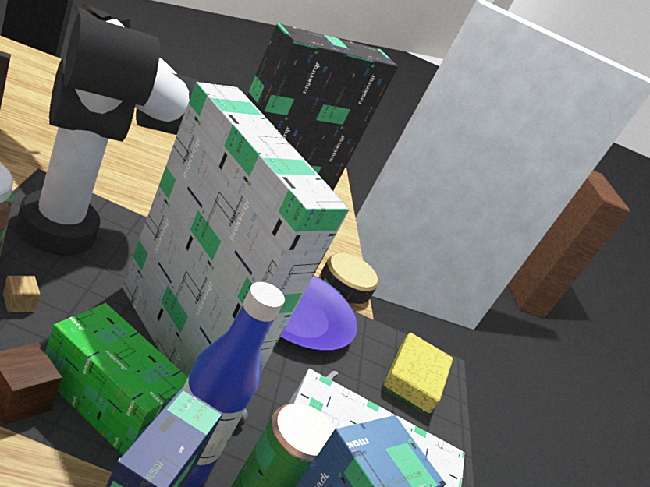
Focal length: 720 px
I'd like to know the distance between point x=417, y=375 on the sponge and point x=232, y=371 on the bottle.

392 millimeters

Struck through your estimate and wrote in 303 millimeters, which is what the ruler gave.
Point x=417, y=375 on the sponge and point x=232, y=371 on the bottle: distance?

303 millimeters

